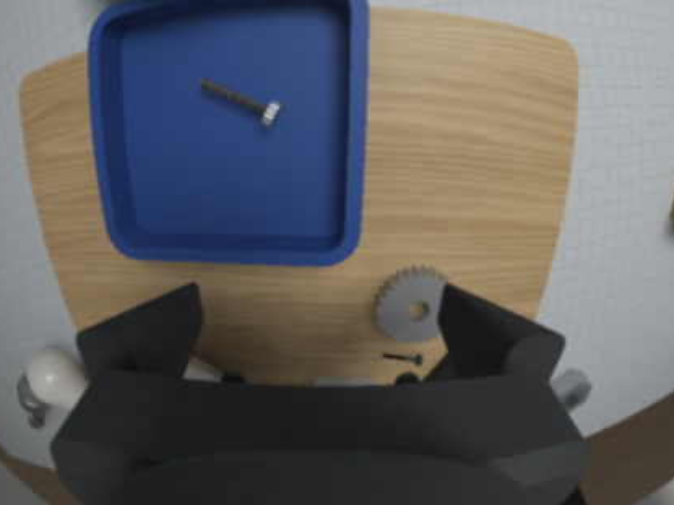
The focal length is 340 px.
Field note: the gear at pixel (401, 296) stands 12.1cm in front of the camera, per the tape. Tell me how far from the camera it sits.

12.1cm

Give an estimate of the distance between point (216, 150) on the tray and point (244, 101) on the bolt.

2cm

